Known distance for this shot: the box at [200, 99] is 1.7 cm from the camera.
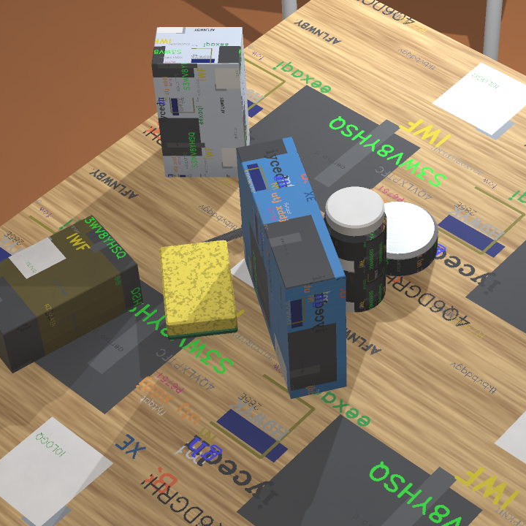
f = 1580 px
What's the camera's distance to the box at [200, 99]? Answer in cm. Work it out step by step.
1.7 cm can't be right, so I'll go by the picture.
Physical span ≈ 9.8 cm
Endpoints: (156, 105), (246, 98)
Span in the image = √((246 - 156)² + (105 - 98)²) = 90 px
Depth = focal length × physical span / span in the image = 1580 × 9.8 / 90 = 172.0 cm
